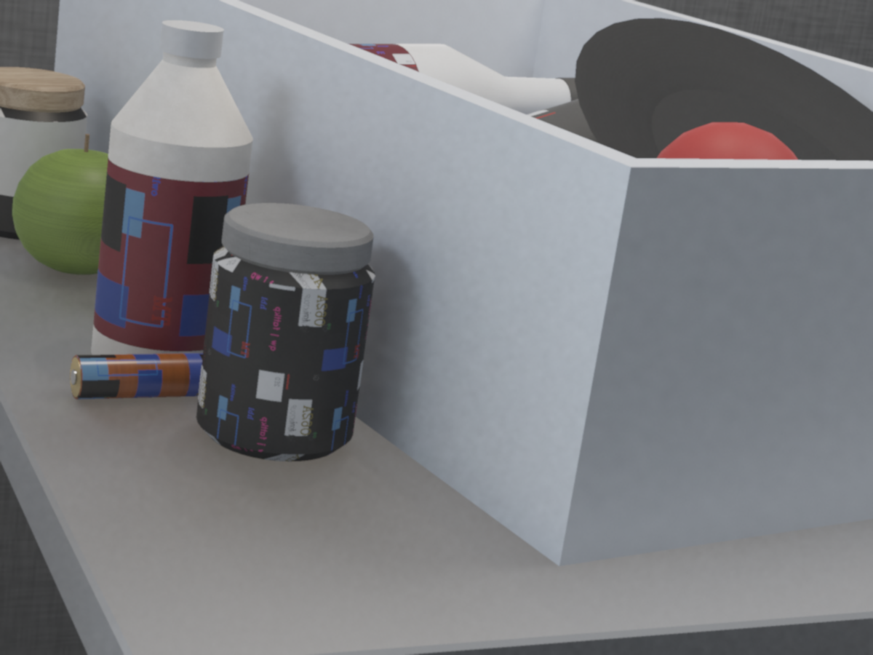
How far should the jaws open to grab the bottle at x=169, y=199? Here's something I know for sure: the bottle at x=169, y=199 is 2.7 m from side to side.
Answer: I think there's been a mix-up: it looks like 2.7 inches, not 2.7 m.
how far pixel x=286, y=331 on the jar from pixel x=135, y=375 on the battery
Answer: approximately 4 inches
